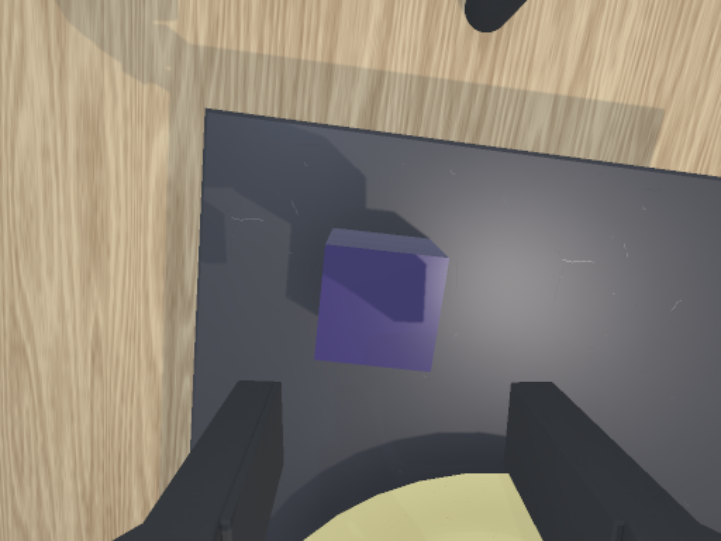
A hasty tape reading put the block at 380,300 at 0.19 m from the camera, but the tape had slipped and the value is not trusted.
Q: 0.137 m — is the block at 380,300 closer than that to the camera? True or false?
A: false
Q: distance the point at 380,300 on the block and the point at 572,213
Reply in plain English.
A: 0.106 m or so.
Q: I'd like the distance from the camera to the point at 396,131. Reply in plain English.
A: That's 0.888 m.
